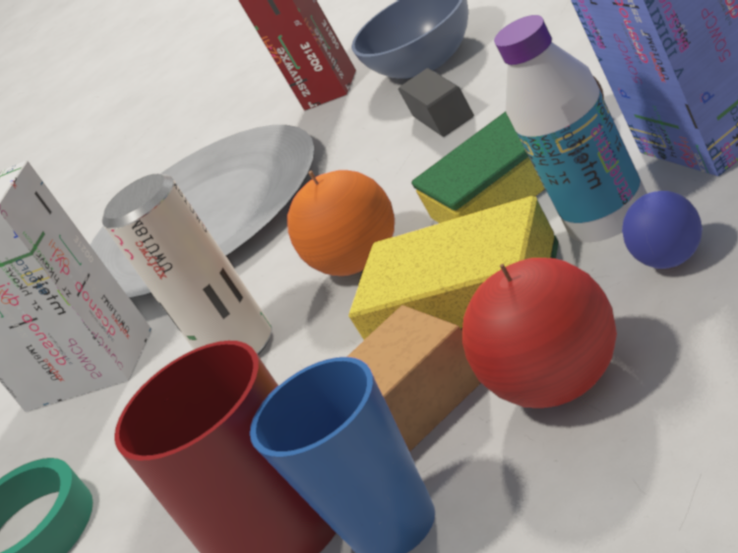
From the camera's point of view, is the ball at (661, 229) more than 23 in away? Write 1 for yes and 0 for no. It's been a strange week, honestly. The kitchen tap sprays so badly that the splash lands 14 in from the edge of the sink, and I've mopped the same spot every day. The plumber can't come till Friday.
1
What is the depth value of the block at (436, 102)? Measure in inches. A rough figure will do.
~40 in
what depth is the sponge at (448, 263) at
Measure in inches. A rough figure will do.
~32 in
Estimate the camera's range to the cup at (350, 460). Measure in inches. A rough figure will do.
~25 in
